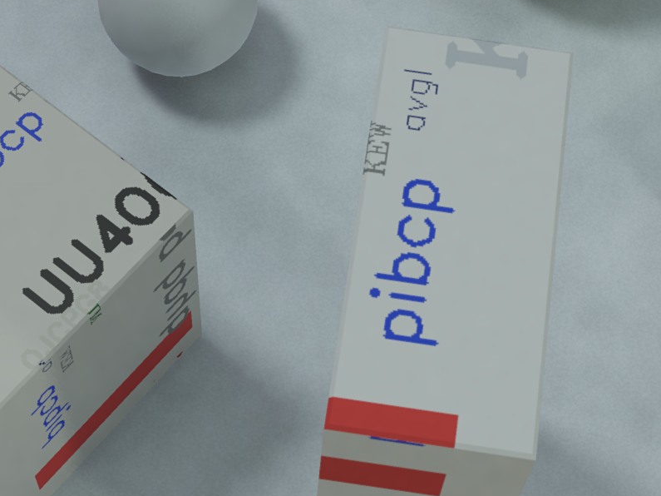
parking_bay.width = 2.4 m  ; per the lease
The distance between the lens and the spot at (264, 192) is 0.506 m.
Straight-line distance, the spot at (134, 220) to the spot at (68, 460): 0.079 m.
